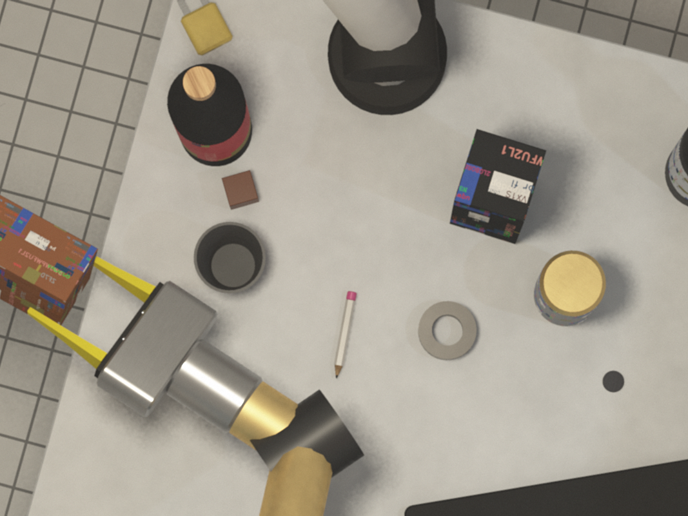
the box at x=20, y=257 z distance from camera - 2.92 m
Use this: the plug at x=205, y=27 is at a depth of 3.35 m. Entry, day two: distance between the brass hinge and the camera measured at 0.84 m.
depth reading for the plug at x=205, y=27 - 3.35 m
